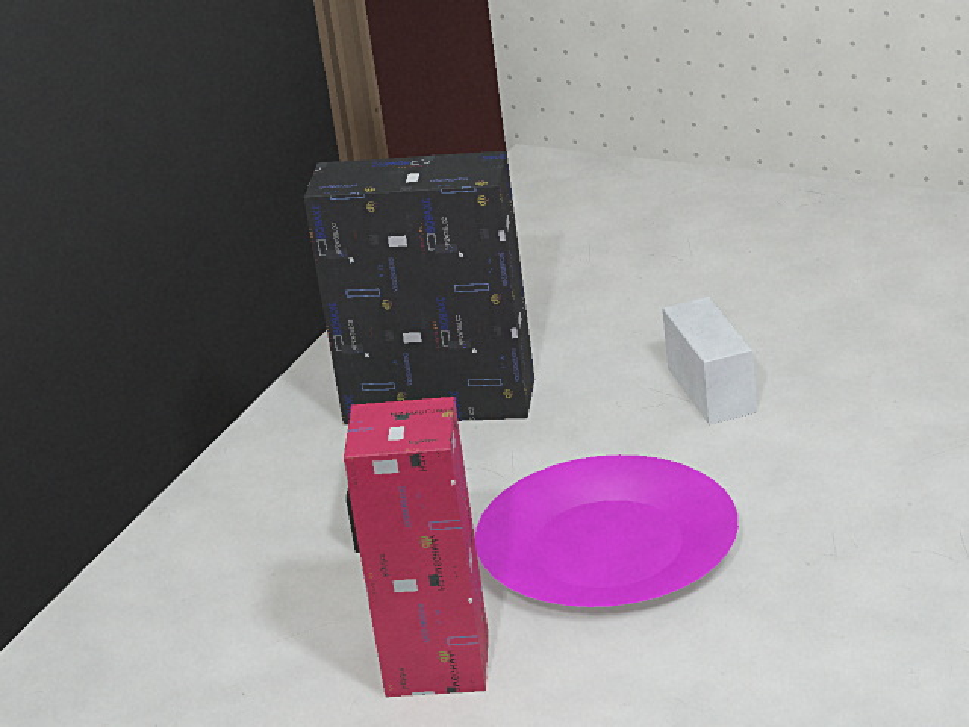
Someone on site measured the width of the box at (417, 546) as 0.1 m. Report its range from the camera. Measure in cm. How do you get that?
True span = 10.0 cm (from the question)
Endpoints: (360, 556), (474, 539)
Span in the image = sqrt((474 - 360)^2 + (556 - 539)^2) = 115 px
Focal length ≈ 2350 px
Distance from the camera = focal length * true span / span in the image = 2350 * 10.0 / 115 = 204.3 cm
